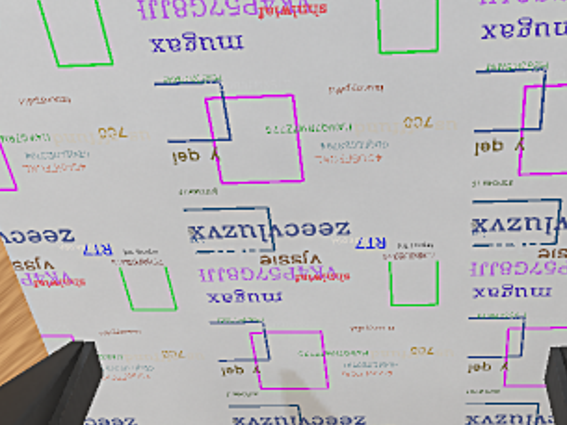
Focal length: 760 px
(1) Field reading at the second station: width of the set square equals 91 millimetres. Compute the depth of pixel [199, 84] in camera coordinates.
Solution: 171 millimetres
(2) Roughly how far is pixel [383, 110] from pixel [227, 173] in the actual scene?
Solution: 41 millimetres
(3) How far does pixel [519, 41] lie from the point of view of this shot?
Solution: 155 millimetres
